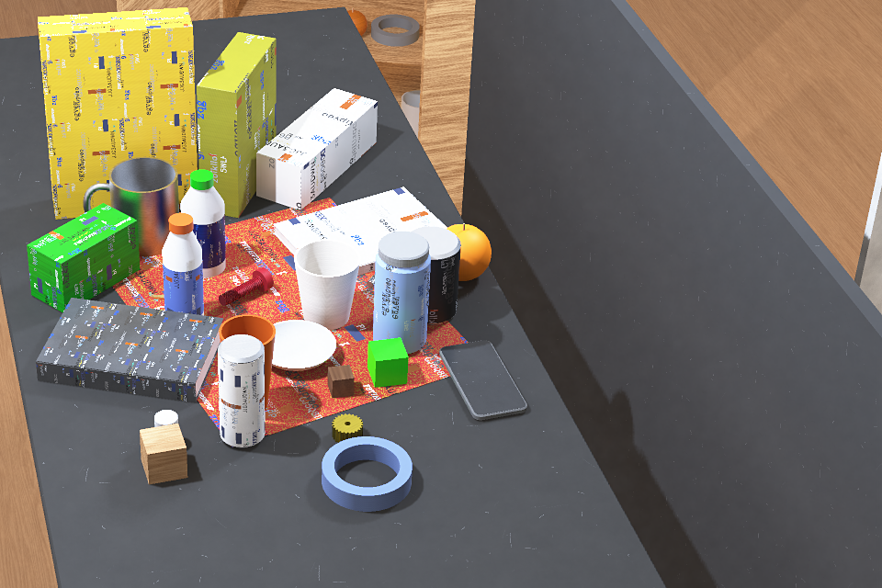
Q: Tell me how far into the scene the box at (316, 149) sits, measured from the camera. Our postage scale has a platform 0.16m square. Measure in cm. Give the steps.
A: Real span: about 10.0 cm
Edges: (293, 122), (340, 174)
Apparent span = sqrt((340 - 293)^2 + (174 - 122)^2) = 70 px
Focal length: about 1880 px
Depth = focal length * real span / apparent span = 1880 * 10.0 / 70 = 268.6 cm
